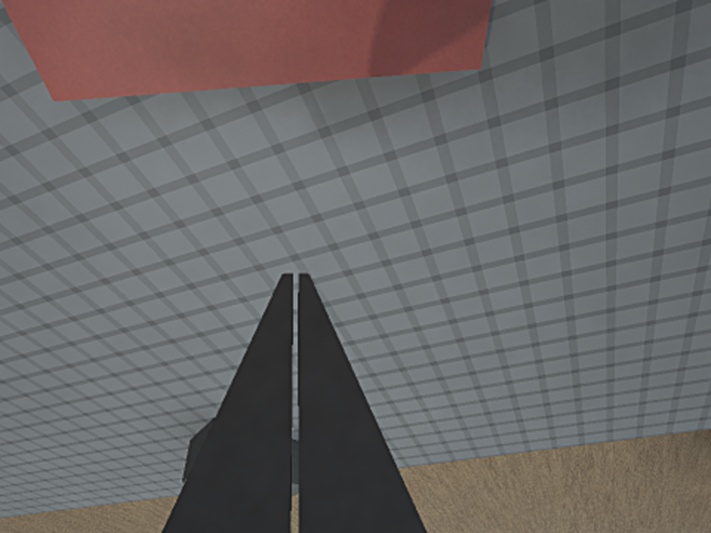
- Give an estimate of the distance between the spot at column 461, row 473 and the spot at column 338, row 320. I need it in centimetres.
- ~279 cm
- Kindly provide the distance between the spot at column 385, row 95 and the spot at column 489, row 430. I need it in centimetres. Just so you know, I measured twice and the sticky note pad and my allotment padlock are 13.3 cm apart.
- ~21.9 cm
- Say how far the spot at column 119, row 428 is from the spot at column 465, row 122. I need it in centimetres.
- ~25.9 cm
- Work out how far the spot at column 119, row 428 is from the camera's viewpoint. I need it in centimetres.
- ~28.7 cm
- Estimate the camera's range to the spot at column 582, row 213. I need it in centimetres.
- ~17.2 cm
